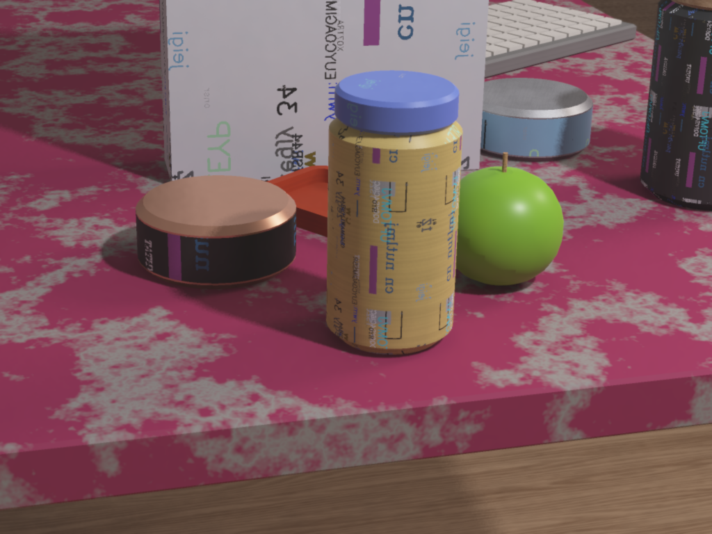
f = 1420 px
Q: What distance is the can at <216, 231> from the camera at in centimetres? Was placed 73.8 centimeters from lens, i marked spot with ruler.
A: 73.8 centimeters
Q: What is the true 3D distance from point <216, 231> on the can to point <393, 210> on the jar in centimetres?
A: 12.5 centimeters
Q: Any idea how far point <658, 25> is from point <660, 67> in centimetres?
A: 2.5 centimeters
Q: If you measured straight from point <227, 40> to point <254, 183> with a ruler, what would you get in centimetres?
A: 11.6 centimeters
